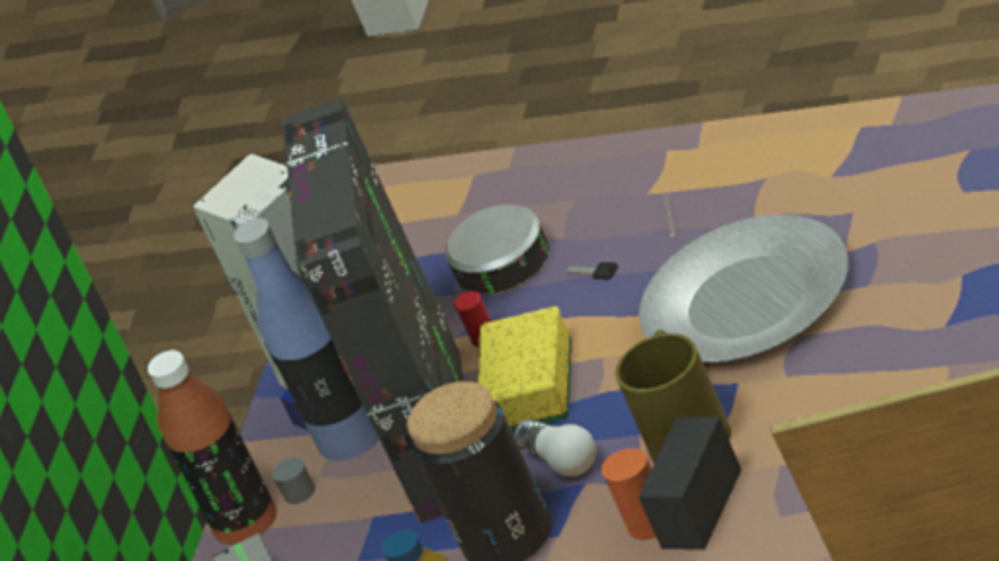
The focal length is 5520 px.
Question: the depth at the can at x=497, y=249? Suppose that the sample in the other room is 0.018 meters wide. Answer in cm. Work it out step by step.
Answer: Physical span ≈ 8.5 cm
Edge pixels: (451, 270), (542, 229)
Apparent span = √((542 - 451)² + (270 - 229)²) = 100 px
Depth = focal length · physical span / apparent span = 5520 · 8.5 / 100 = 469.2 cm
